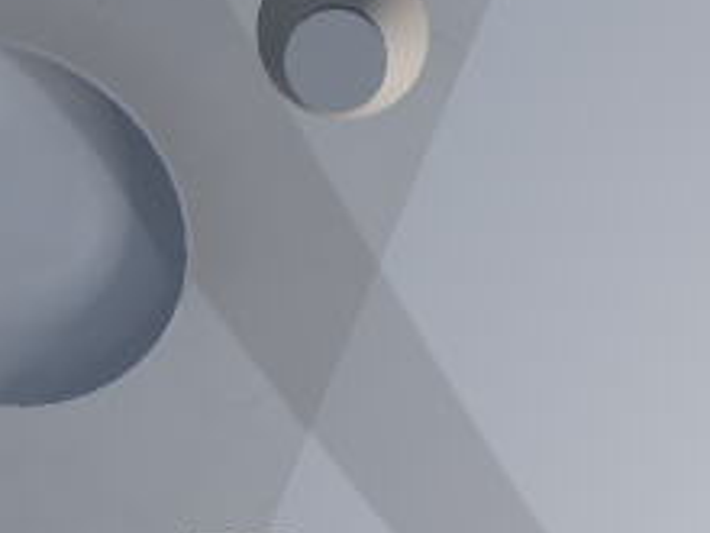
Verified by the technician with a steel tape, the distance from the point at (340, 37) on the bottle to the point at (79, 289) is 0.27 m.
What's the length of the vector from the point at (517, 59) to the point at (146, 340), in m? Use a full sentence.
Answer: The Euclidean distance from the point at (517, 59) to the point at (146, 340) measures 0.23 m.
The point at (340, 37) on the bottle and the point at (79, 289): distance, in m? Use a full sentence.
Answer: Taking depth into account, the point at (340, 37) on the bottle and the point at (79, 289) are 0.27 m apart.
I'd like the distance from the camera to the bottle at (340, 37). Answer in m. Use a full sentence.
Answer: In camera coordinates, the bottle at (340, 37) has a depth of 0.28 m.
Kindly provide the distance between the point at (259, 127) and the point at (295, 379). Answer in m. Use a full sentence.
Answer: Going straight from the point at (259, 127) to the point at (295, 379) covers 0.14 m.
